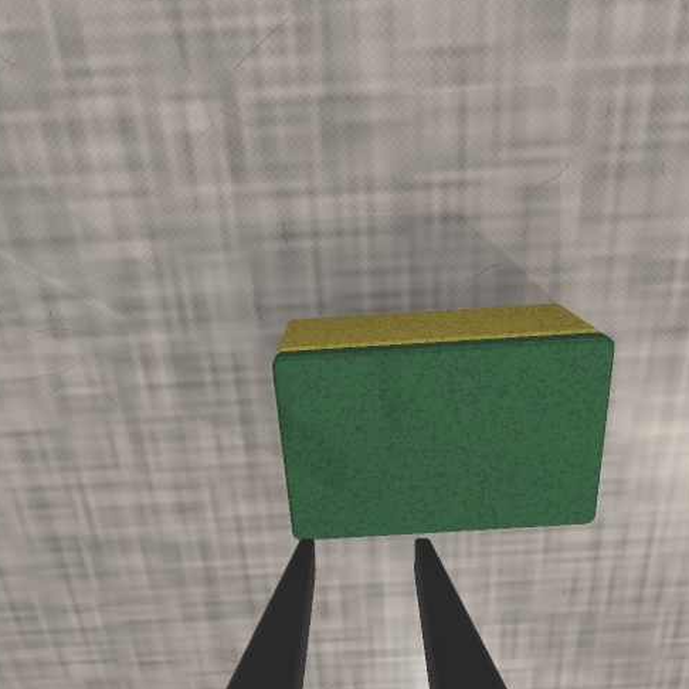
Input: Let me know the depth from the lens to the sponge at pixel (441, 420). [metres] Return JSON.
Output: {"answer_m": 0.137}
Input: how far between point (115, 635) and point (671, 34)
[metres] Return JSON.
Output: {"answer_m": 0.27}
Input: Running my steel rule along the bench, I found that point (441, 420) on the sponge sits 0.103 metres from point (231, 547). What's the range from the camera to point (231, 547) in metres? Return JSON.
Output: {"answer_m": 0.193}
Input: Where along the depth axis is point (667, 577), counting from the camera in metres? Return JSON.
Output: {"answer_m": 0.197}
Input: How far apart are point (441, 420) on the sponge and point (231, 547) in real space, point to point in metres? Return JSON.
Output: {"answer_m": 0.103}
